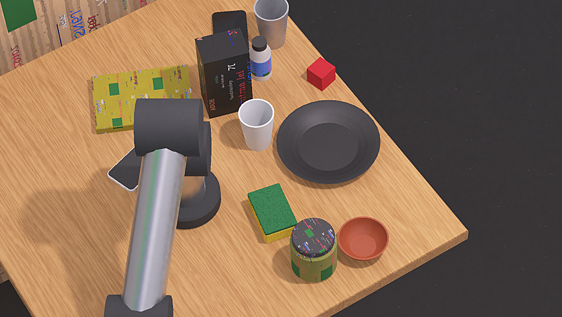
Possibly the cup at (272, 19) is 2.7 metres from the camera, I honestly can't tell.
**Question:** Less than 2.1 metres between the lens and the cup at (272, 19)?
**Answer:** No.

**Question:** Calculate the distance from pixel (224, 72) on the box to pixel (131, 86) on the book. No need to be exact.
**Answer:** 0.2 metres.

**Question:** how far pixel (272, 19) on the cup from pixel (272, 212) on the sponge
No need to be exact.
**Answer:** 0.5 metres.

